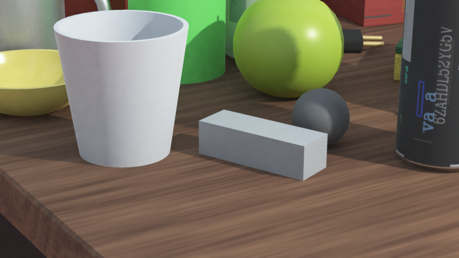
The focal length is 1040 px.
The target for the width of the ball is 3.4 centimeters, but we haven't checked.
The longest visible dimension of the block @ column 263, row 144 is 7.8 centimeters.
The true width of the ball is 3.5 centimeters.
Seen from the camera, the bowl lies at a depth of 73.5 centimeters.
